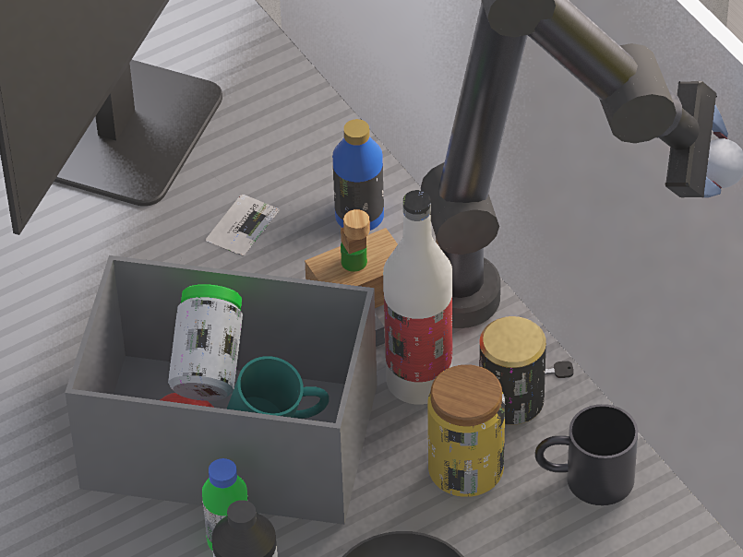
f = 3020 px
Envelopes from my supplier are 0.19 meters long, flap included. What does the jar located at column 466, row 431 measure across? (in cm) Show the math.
Distance from the camera: about 328.3 cm
Opposite edges: (428, 430), (504, 430)
Span in pixels = 504 - 428 = 76 px
True span = distance from the camera * span in pixels / focal length = 328.3 * 76 / 3020 = 8.3 cm
